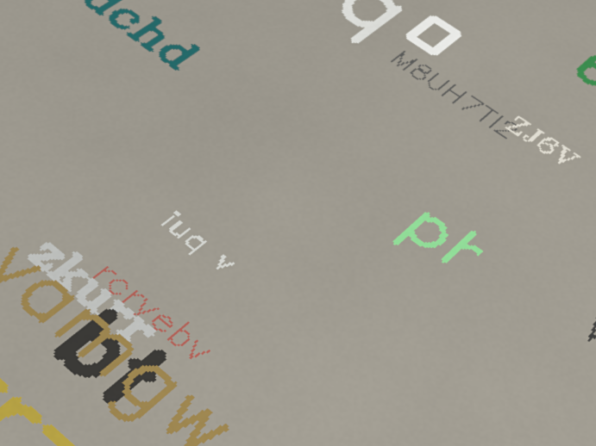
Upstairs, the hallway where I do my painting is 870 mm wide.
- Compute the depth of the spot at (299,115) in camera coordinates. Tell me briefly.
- Roughly 208 mm from the viewpoint.
